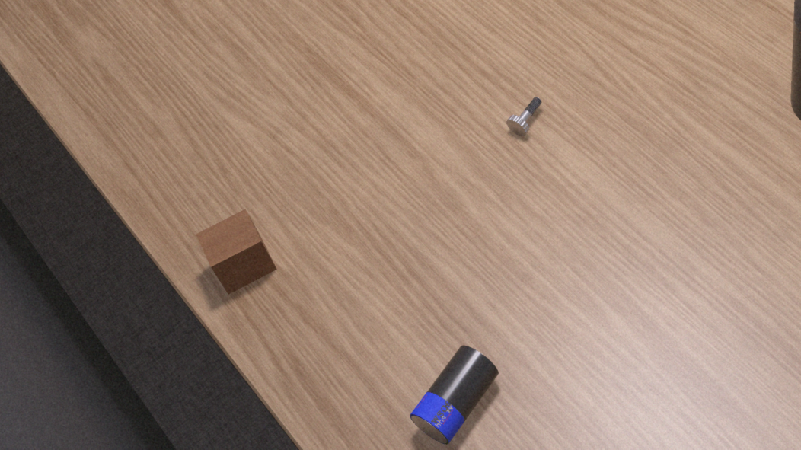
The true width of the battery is 3 centimeters.
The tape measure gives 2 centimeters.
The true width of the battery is 2 centimeters.
